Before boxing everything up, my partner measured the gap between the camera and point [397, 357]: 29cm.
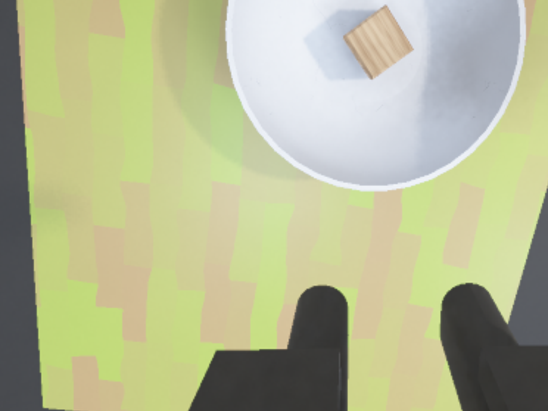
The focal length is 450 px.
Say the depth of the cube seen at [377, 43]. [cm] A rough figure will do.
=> 21cm
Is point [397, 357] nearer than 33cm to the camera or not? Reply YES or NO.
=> YES
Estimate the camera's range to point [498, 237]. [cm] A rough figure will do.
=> 26cm
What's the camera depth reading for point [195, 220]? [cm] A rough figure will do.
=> 28cm
